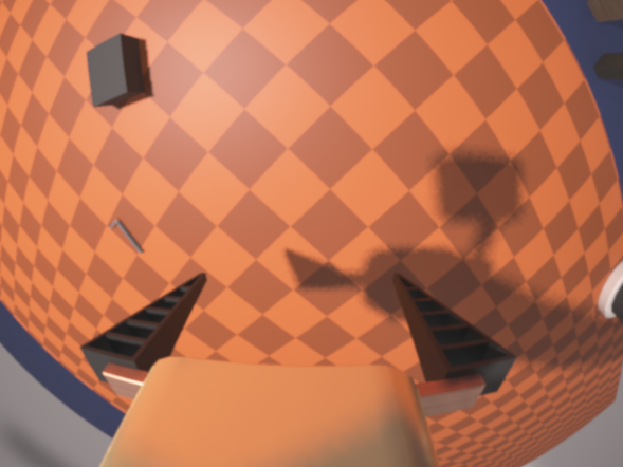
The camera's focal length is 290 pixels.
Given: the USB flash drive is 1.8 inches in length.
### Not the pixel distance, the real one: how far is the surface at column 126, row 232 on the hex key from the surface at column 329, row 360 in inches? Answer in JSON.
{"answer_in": 9.3}

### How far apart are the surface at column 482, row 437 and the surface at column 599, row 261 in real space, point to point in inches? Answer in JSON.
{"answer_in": 16}

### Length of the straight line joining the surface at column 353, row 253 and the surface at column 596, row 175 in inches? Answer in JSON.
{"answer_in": 10.5}

